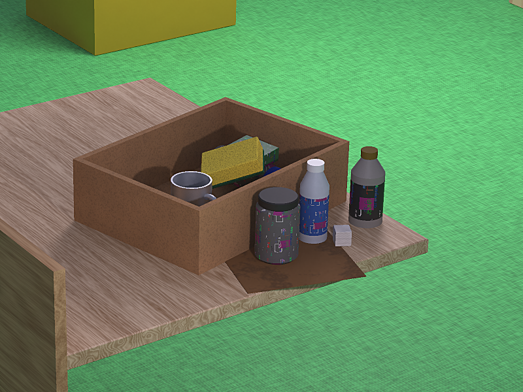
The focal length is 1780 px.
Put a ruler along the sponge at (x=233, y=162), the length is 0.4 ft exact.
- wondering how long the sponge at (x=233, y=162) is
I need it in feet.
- 0.4 ft
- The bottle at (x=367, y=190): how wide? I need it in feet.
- Approx. 0.2 ft
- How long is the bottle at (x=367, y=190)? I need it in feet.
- Approx. 0.5 ft
